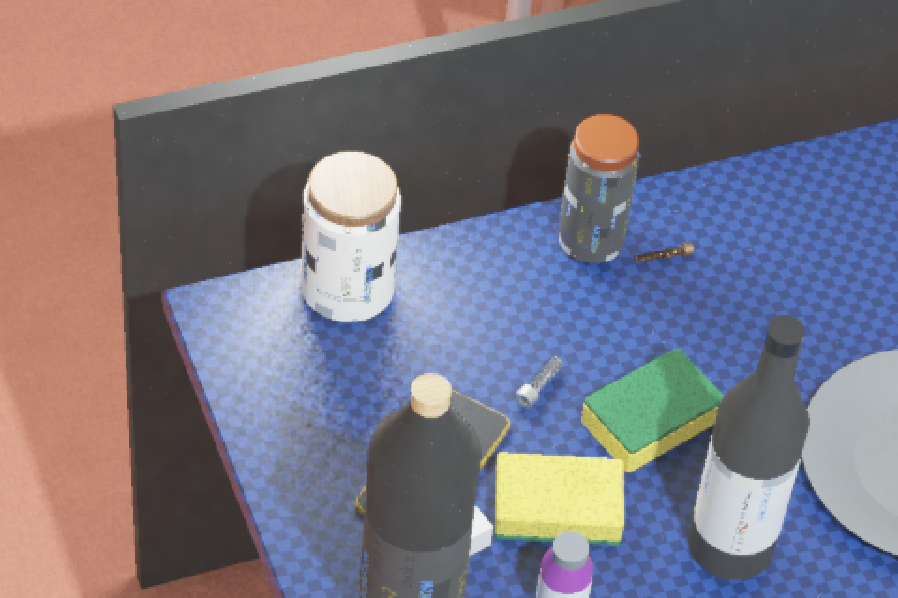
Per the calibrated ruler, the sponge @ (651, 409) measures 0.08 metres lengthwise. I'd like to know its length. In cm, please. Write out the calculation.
True size = 8.0 cm (given)
Answer: 8.0 cm
